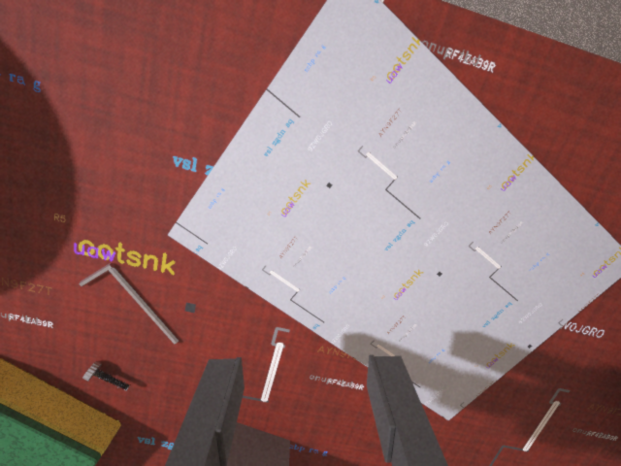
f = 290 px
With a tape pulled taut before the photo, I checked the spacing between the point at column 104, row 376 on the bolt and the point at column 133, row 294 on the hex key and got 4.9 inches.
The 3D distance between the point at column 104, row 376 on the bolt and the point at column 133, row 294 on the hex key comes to 4.9 inches.
